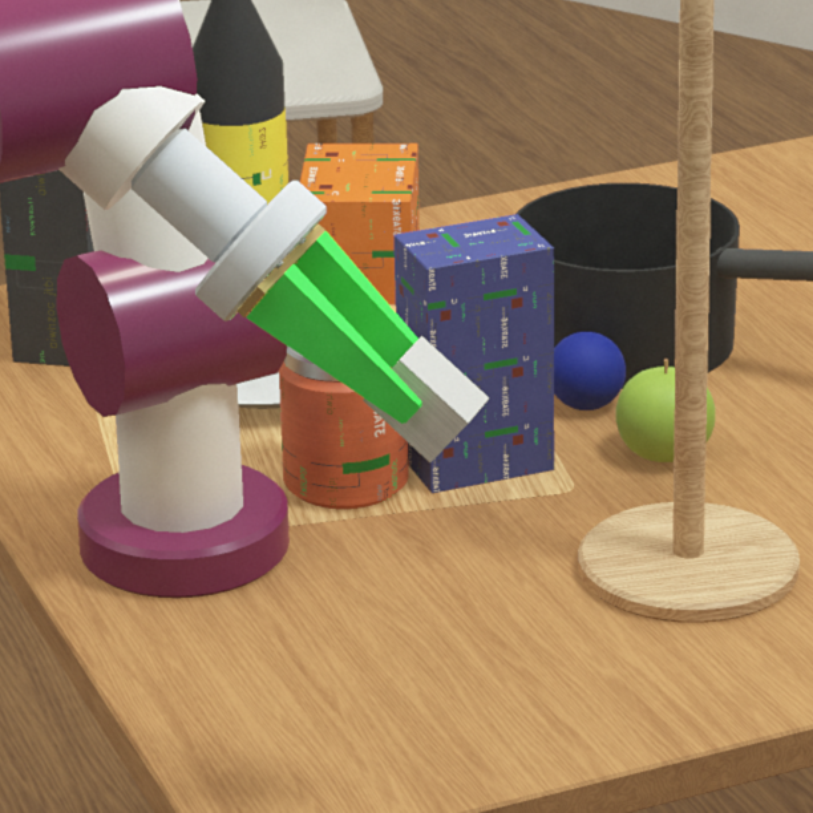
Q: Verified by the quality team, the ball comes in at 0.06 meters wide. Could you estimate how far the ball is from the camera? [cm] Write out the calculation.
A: Real size ≈ 6.0 cm, as given
Edges: (554, 371), (625, 371)
Apparent size = 625 - 554 = 71 px
Focal length ≈ 3210 px
Depth = focal length × real size / apparent size = 3210 × 6.0 / 71 = 271.3 cm
